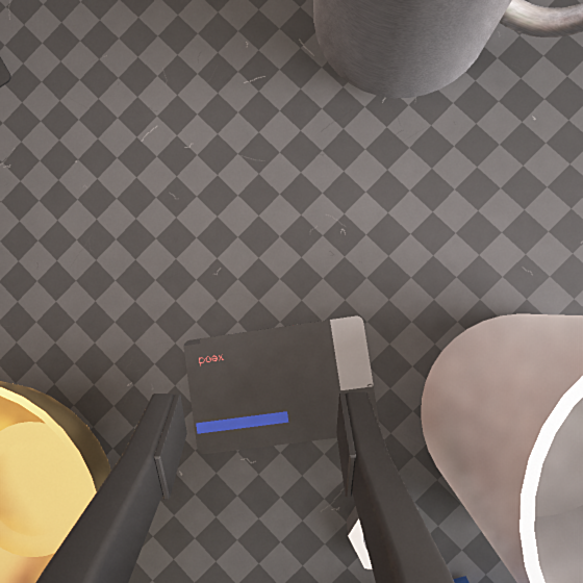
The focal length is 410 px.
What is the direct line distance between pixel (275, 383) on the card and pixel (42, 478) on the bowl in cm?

12.1

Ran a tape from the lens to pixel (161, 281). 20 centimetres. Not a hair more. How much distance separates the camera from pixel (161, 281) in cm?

20

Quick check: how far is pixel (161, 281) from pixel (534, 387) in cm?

16

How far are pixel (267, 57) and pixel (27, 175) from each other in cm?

13.3

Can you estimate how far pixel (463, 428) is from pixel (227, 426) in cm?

10.7

